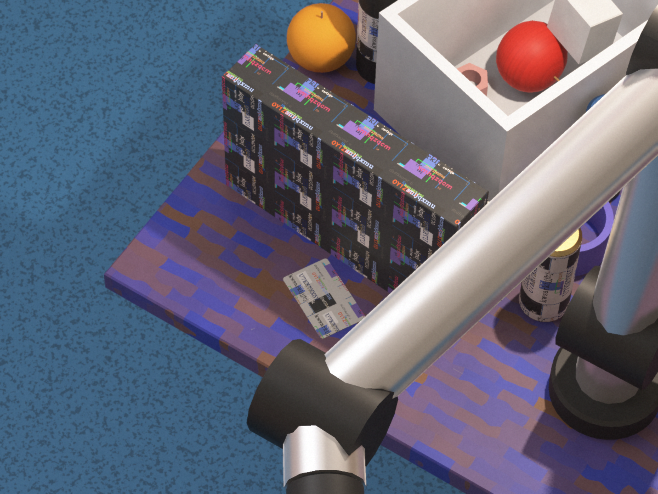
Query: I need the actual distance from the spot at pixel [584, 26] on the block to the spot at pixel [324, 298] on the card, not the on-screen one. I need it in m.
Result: 0.41 m
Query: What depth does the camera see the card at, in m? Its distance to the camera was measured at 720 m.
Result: 720 m can't be right. It looks like about 2.36 m.
